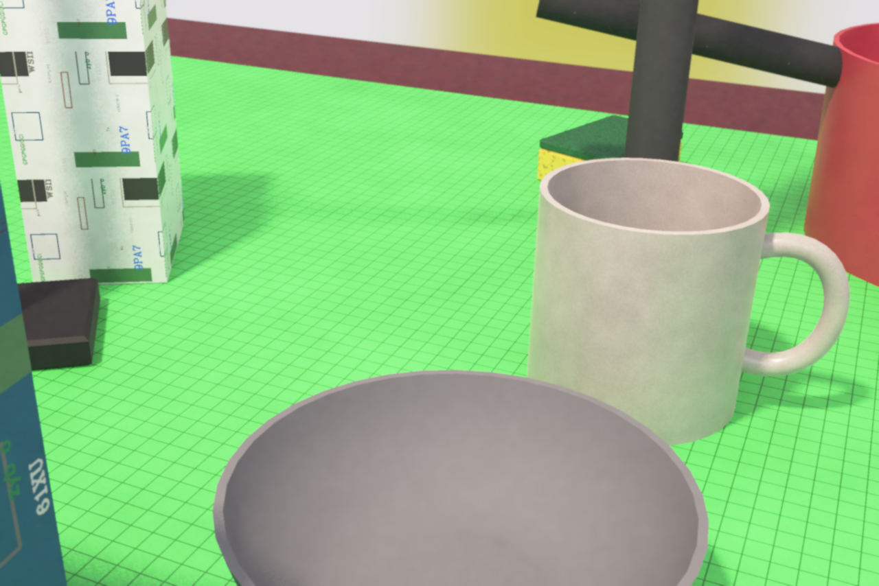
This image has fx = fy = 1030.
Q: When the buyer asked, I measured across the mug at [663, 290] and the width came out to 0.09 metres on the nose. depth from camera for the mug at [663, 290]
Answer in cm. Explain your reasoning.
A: Actual size ~ 9.0 cm (as stated)
Edge pixels: (532, 293), (846, 315)
Size in pixels = sqrt((846 - 532)**2 + (315 - 293)**2) = 315 px
Depth = focal length * actual size / size in pixels = 1030 * 9.0 / 315 = 29.4 cm
